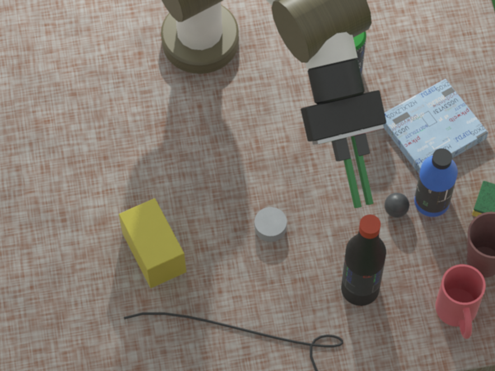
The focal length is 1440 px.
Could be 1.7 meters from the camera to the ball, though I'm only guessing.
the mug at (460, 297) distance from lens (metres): 2.22
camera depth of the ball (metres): 2.25
